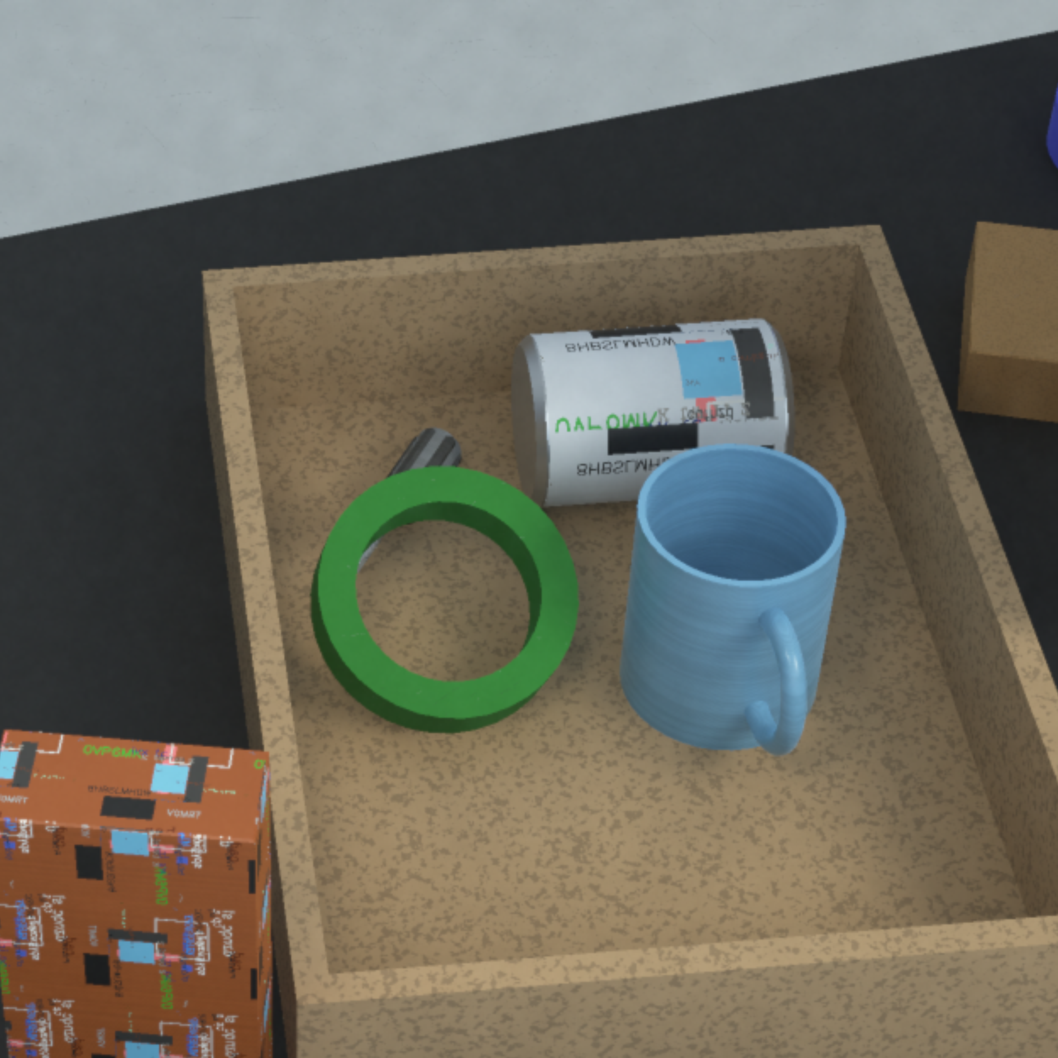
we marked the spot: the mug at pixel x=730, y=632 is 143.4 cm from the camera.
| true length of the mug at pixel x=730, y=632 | 14.8 cm. |
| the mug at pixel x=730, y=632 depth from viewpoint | 143.4 cm. |
